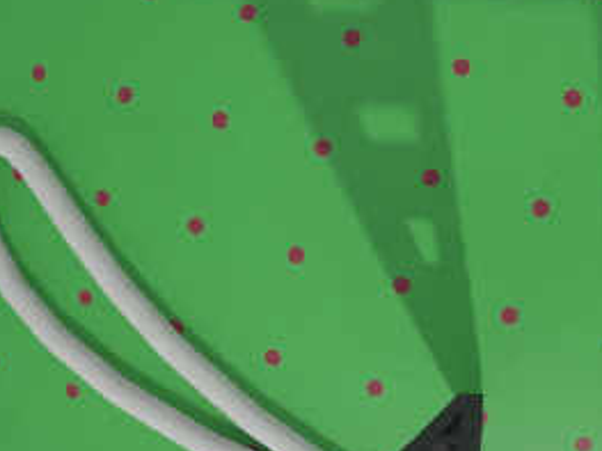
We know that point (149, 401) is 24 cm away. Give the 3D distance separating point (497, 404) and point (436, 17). 10 cm
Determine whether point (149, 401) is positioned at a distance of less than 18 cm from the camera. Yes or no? No
